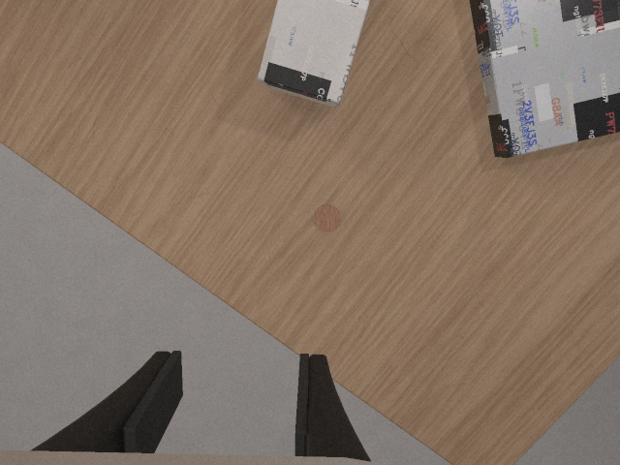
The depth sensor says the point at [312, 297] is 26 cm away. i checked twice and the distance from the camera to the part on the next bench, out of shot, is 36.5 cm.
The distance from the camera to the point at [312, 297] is 26 cm.
